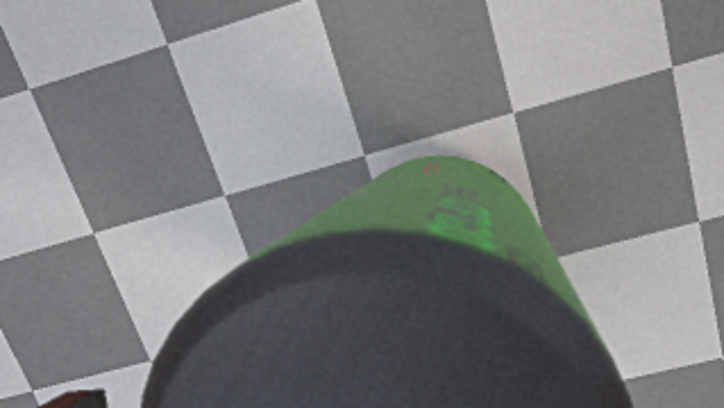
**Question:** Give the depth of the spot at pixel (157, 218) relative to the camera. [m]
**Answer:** 0.202

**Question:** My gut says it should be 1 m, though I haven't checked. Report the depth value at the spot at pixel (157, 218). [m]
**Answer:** 0.202

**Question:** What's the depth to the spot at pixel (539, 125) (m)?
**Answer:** 0.17

